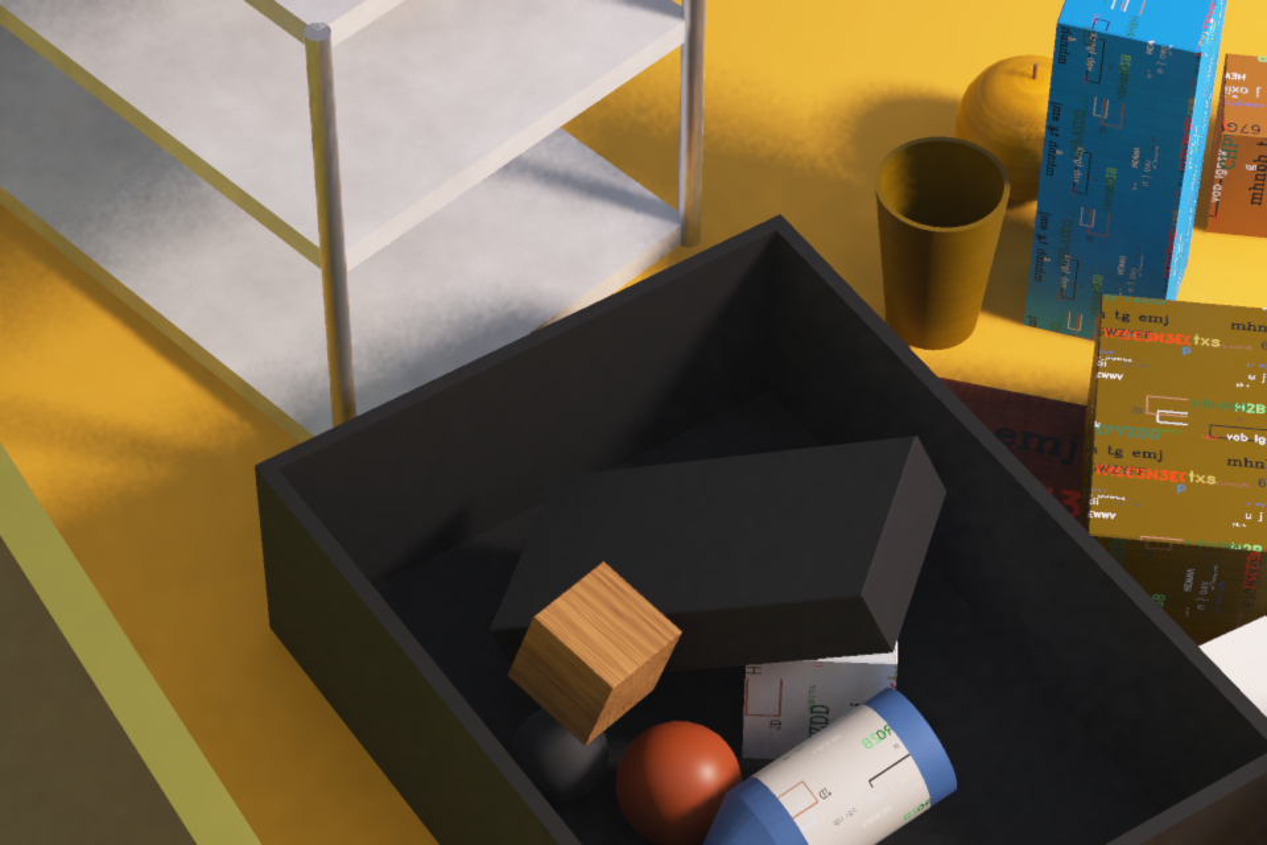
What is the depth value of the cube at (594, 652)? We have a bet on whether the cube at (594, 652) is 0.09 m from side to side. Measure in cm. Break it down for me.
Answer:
Real size ≈ 6.7 cm
Opposite edges: (544, 707), (643, 599)
Size in the image = √((643 − 544)² + (707 − 599)²) = 147 px
Focal length ≈ 4180 px
Distance = focal length × real size / size in the image = 4180 × 6.7 / 147 = 190.5 cm
